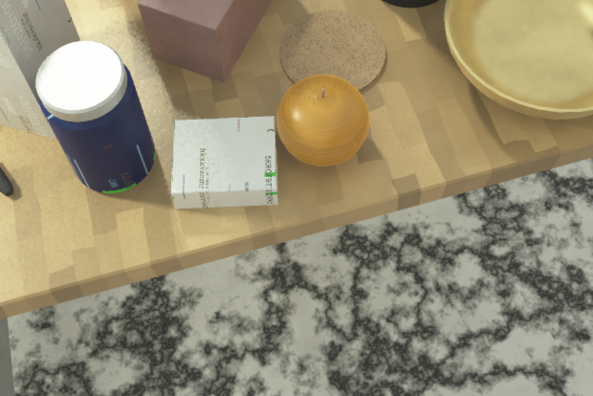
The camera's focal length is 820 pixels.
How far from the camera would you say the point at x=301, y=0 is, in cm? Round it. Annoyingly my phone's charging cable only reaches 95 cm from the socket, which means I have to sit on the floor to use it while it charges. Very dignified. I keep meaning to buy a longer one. 78 cm
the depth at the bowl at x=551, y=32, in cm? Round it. 75 cm
